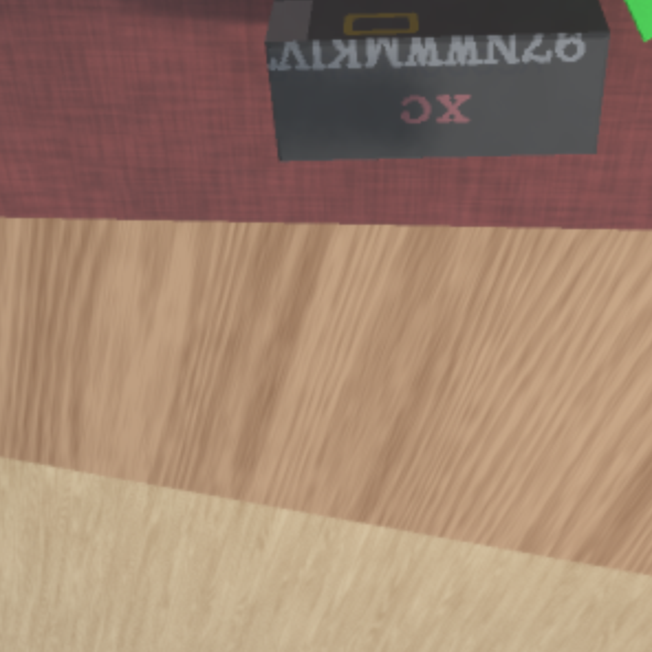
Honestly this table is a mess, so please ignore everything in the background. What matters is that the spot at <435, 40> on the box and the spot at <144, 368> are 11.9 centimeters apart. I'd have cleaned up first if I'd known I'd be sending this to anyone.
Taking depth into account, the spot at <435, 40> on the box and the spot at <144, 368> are 11.9 centimeters apart.
